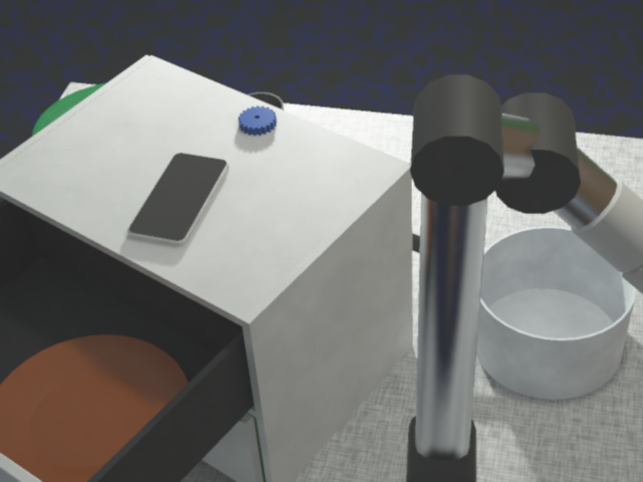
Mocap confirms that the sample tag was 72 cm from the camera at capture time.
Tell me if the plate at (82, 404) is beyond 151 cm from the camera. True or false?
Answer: false
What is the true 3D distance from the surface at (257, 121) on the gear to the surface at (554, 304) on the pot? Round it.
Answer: around 49 cm
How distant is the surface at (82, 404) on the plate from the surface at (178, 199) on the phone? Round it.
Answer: around 25 cm
